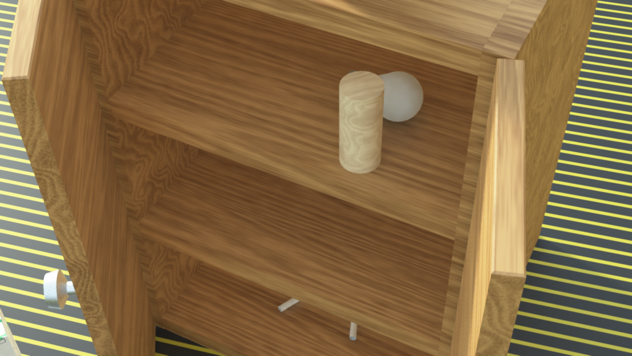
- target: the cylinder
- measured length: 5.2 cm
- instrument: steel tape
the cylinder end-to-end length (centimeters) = 5.2
